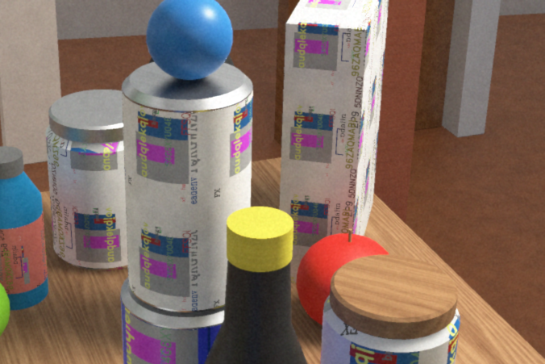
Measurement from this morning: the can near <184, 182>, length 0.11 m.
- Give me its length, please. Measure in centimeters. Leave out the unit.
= 11
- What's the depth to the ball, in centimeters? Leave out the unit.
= 47.2
